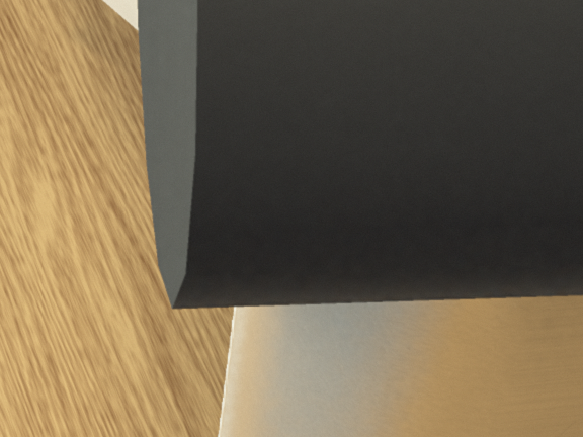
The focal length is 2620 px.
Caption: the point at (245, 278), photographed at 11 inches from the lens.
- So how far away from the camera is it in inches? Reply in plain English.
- That's 11 inches.
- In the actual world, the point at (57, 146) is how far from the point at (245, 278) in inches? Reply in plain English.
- 25.3 inches
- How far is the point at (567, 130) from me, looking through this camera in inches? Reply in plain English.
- Depth: 10.4 inches.
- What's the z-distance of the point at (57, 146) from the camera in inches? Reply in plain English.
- 36.1 inches.
